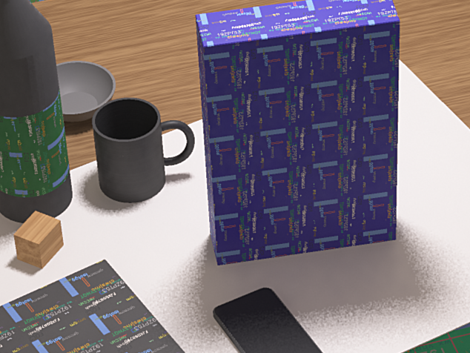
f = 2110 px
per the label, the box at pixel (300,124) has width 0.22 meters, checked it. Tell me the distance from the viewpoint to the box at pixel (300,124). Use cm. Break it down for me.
Real size ≈ 22.0 cm (from the question)
Opposite edges: (203, 134), (397, 121)
Size in the image = sqrt((397 - 203)^2 + (134 - 121)^2) = 194 px
Depth = focal length * real size / size in the image = 2110 * 22.0 / 194 = 239.3 cm
